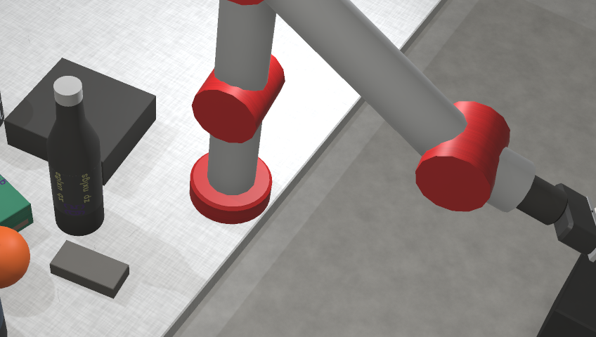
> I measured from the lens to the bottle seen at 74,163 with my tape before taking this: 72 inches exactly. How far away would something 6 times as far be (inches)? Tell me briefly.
That would be 432 inches.
